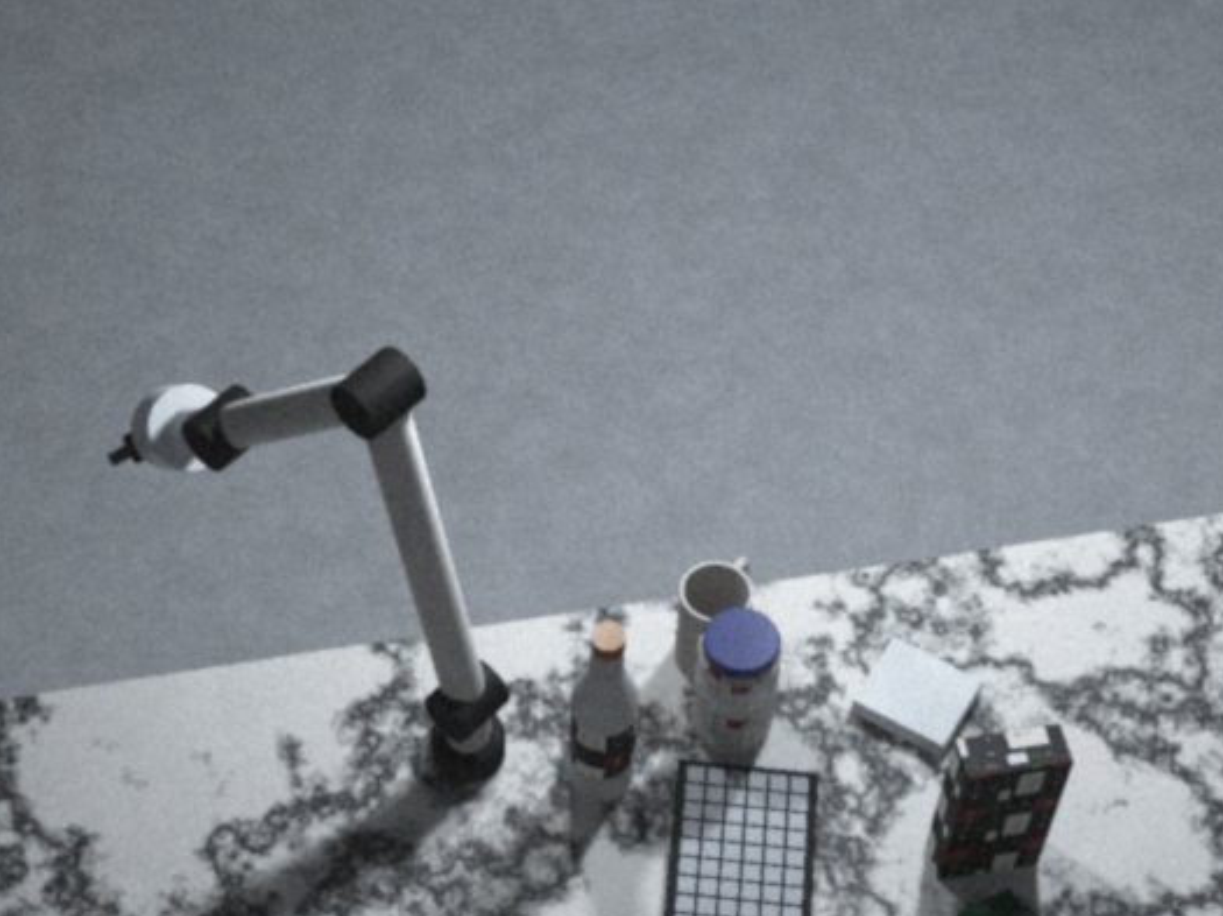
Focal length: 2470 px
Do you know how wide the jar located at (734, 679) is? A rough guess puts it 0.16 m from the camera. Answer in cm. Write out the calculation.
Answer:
Depth: about 222.5 cm
Endpoints: (694, 675), (778, 685)
Size in the image = sqrt((778 - 694)^2 + (685 - 675)^2) = 85 px
Physical size = depth * size in the image / focal length = 222.5 * 85 / 2470 = 7.7 cm
